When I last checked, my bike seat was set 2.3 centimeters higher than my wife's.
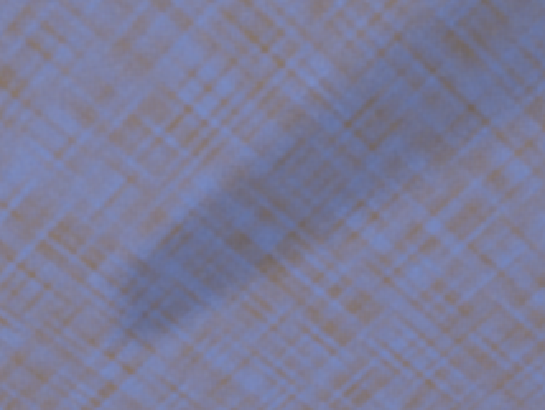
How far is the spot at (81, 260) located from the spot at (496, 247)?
approx. 5.6 centimeters
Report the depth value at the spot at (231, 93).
approx. 12.6 centimeters
